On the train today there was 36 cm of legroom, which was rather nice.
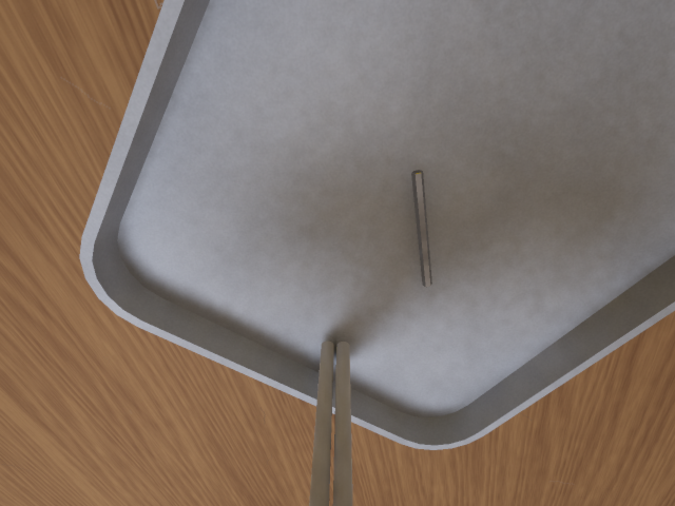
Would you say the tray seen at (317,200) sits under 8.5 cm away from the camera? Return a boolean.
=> false
